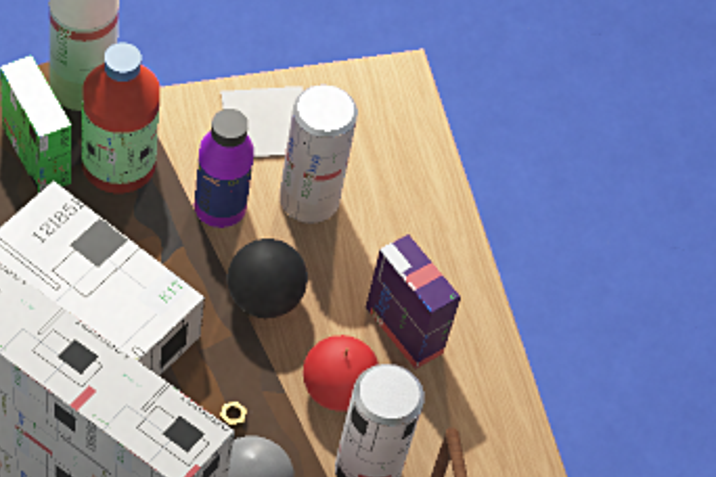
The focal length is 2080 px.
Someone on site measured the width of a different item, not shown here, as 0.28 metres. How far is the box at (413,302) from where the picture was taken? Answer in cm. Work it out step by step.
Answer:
Real size ≈ 9.0 cm
Endpoints: (377, 257), (445, 342)
Size in pixels = sqrt((445 - 377)^2 + (342 - 257)^2) = 109 px
Depth = focal length * real size / size in pixels = 2080 * 9.0 / 109 = 171.7 cm
